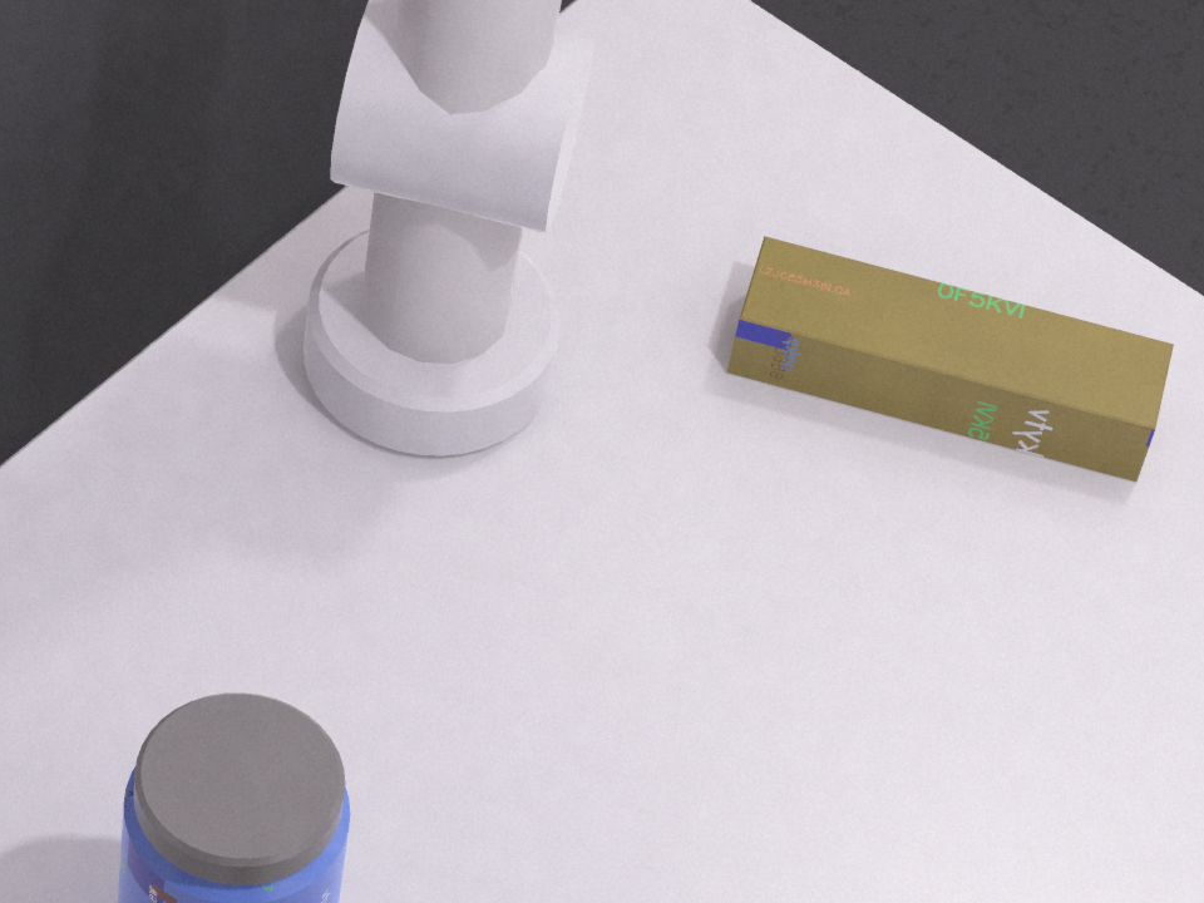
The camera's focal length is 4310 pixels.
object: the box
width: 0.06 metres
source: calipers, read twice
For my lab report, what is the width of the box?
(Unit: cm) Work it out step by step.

True size = 6.0 cm (from the question)
So the width is 6.0 cm.
